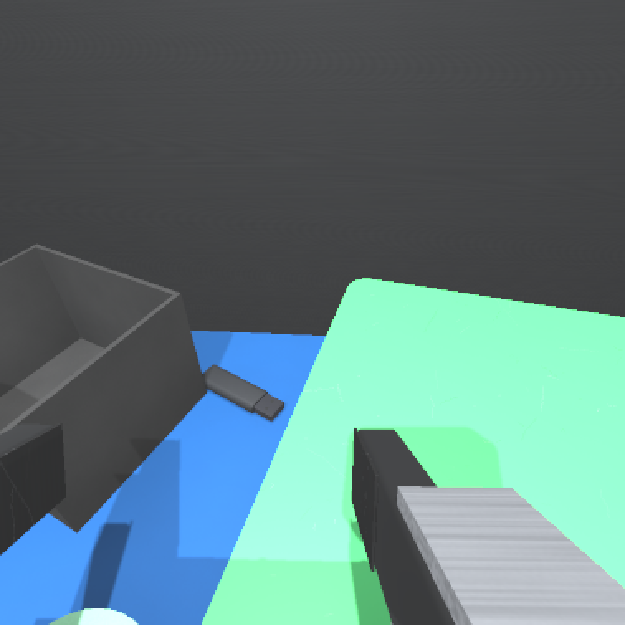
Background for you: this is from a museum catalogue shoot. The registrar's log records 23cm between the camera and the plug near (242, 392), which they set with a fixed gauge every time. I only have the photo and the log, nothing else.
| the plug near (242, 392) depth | 23cm |
